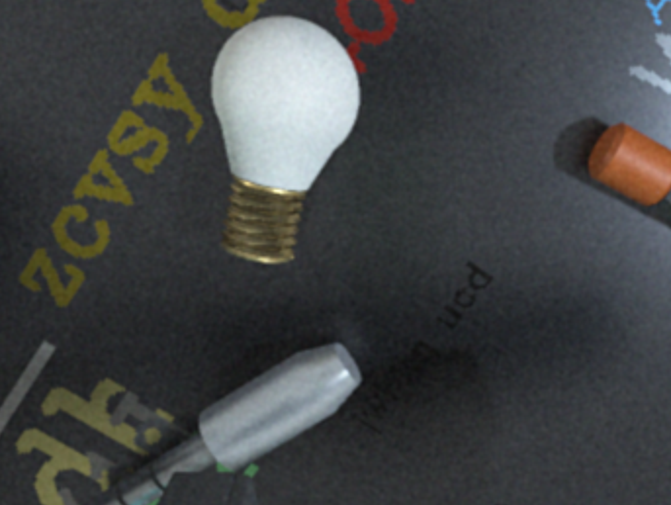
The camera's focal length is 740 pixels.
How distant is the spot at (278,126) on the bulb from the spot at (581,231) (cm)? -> 5.8 centimeters.
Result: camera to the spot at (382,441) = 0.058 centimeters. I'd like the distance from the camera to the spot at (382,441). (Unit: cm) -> 0.058 centimeters can't be right. It looks like about 14.2 centimeters.
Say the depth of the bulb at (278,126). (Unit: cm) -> 10.8 centimeters.
